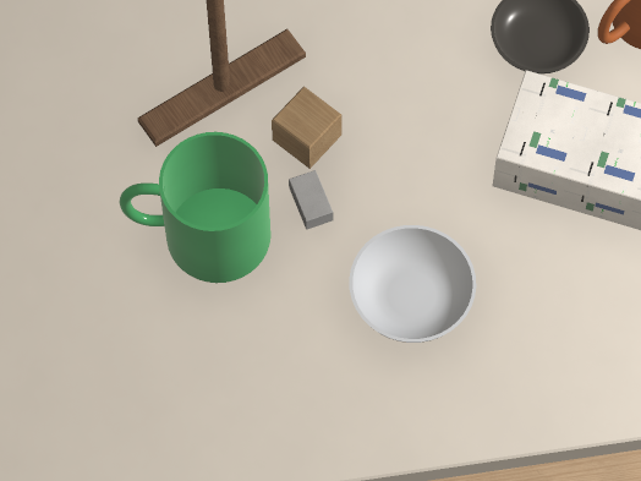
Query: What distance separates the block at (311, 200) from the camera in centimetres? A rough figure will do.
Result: 230 cm
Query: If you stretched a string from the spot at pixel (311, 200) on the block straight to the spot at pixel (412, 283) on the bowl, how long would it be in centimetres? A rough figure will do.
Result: 11 cm
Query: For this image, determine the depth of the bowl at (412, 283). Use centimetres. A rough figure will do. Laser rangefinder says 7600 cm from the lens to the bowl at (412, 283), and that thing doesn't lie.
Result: Roughly 228 cm. The 7600 cm figure must have the wrong number or unit.
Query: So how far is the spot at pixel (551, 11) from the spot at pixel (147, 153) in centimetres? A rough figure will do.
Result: 39 cm
